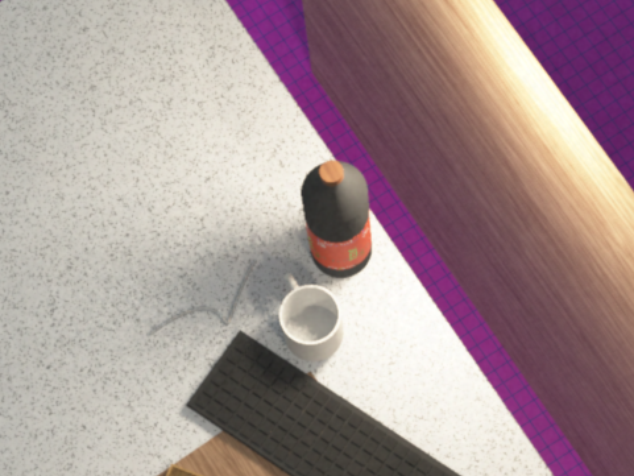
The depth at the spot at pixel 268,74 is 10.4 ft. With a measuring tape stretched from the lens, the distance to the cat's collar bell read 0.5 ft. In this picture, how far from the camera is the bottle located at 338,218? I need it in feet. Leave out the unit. 9.3
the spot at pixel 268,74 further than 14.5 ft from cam no
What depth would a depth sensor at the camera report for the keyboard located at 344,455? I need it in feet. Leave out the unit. 9.7
